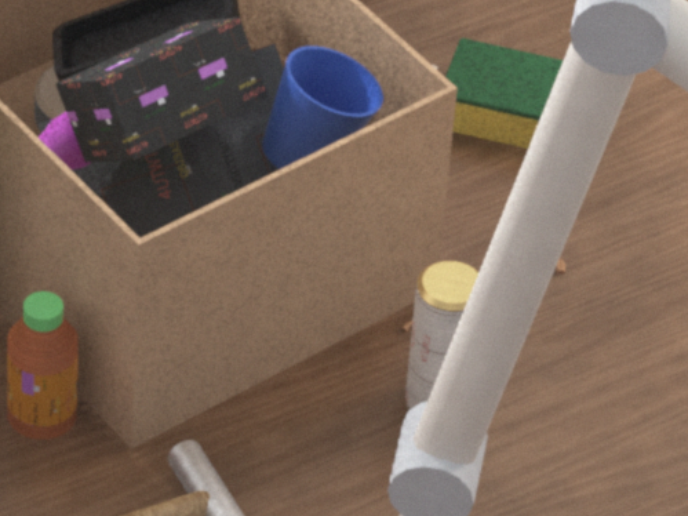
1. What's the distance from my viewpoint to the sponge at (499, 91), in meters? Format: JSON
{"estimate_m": 3.49}
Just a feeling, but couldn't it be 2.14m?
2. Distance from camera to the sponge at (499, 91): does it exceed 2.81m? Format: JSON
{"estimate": true}
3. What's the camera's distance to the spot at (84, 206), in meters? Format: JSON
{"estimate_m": 3.13}
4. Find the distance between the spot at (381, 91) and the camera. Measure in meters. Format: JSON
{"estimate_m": 3.25}
